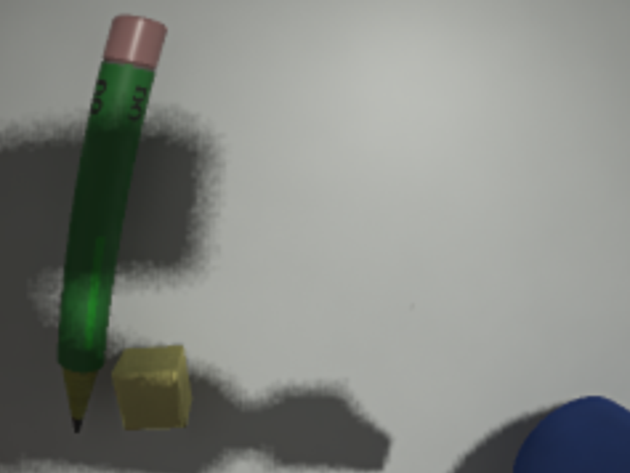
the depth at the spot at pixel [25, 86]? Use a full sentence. Along the camera's viewing axis, the spot at pixel [25, 86] is 130 mm out.
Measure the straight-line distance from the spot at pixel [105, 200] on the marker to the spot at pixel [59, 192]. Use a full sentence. The direct distance between the spot at pixel [105, 200] on the marker and the spot at pixel [59, 192] works out to 24 mm.
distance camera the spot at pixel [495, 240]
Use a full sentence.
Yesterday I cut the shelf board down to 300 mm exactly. The z-distance from the camera to the spot at pixel [495, 240] is 155 mm.
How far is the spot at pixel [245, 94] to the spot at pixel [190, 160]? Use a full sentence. The vector from the spot at pixel [245, 94] to the spot at pixel [190, 160] has a length of 24 mm.
